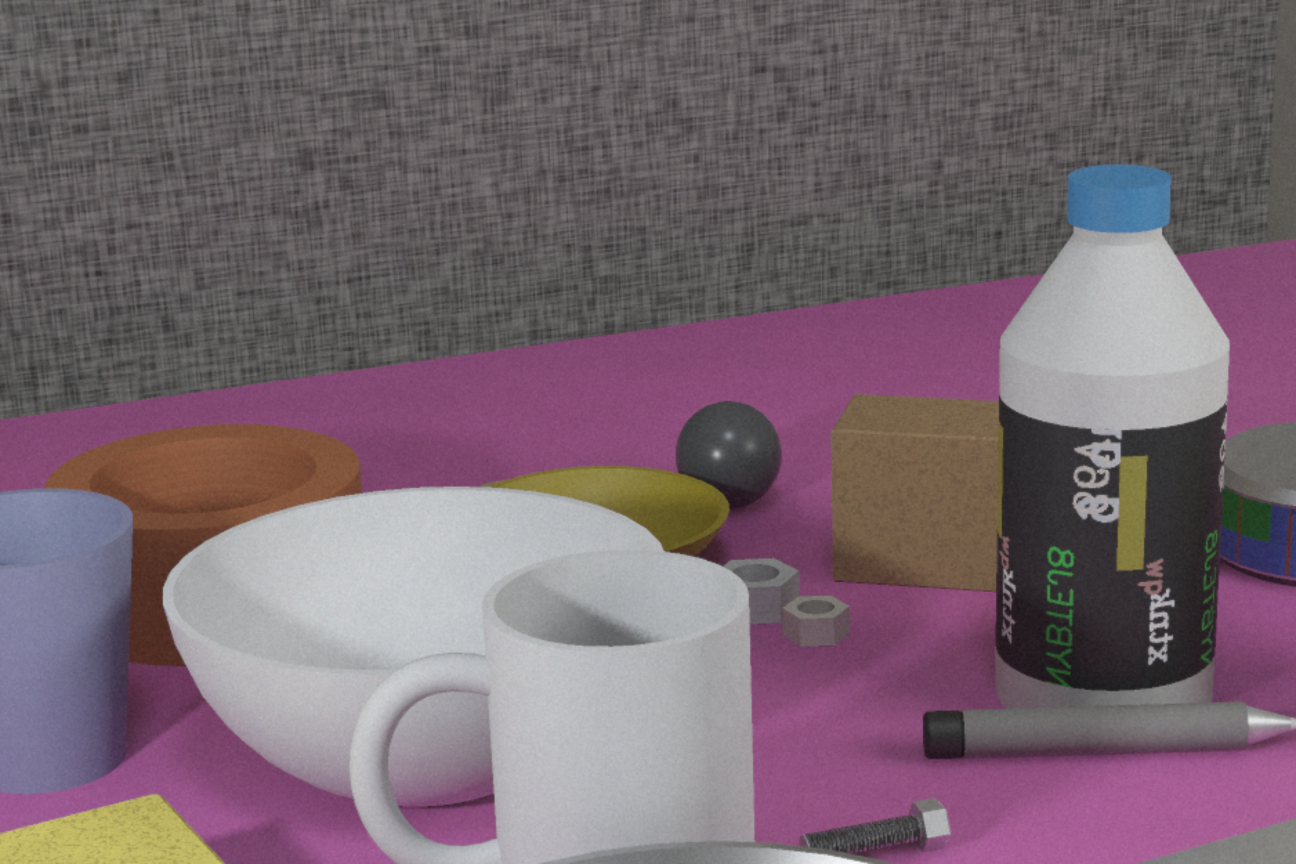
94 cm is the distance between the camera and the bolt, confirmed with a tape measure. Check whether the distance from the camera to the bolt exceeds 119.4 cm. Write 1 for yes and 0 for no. 0
